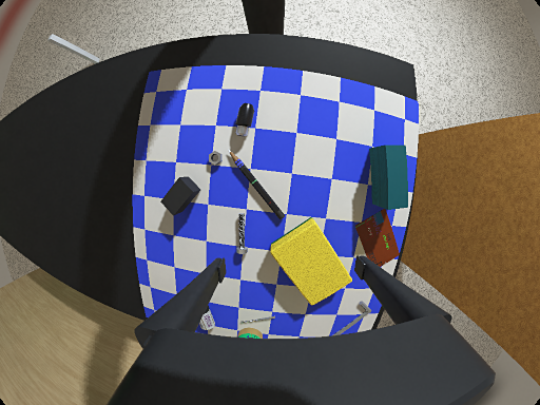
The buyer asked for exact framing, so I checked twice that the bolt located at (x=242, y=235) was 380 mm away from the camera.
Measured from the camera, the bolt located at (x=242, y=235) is 380 mm away.
